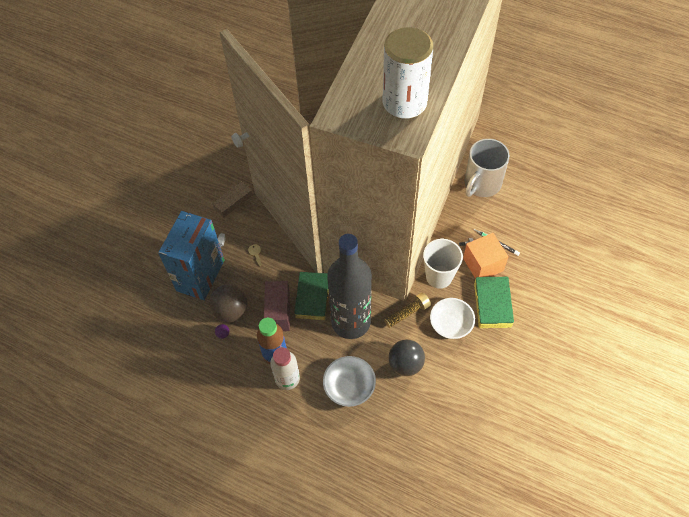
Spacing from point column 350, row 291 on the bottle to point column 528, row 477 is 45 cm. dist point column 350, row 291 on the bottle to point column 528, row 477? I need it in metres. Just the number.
0.45

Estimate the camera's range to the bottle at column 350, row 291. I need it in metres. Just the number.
1.3

